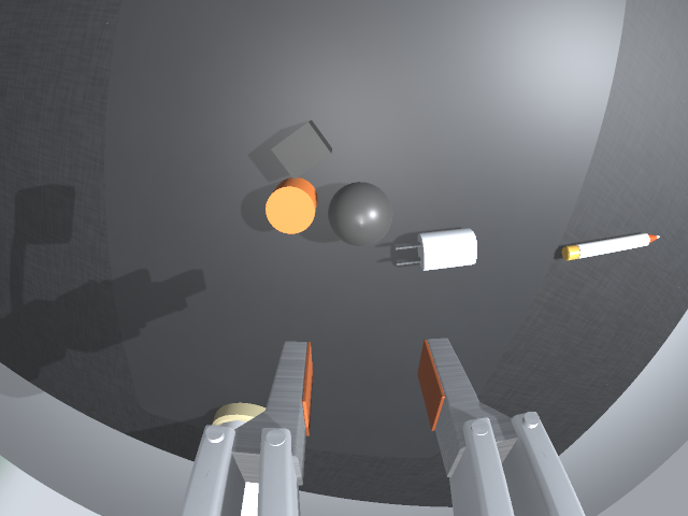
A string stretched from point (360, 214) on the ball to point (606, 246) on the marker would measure 23.1 cm.
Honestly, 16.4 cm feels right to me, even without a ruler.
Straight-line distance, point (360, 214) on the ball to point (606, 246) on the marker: 23.1 cm.
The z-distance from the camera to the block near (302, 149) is 20.5 cm.
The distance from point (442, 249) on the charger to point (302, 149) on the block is 11.6 cm.
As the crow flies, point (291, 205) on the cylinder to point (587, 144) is 23.7 cm.
